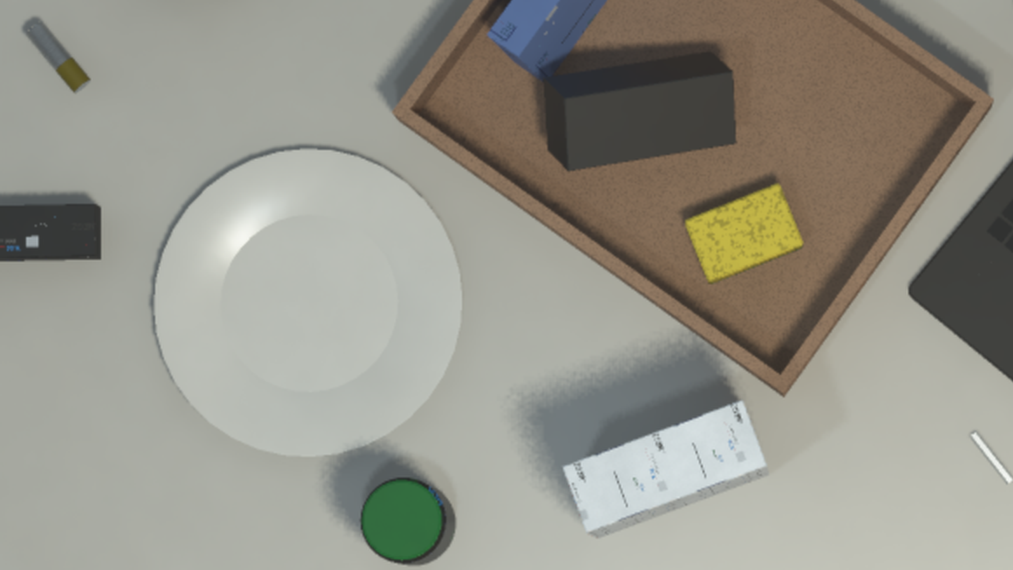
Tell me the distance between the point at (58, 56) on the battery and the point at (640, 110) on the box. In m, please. 0.5m
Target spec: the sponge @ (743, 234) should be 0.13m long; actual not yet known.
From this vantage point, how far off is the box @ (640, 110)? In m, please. 4.4m
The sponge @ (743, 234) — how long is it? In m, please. 0.08m
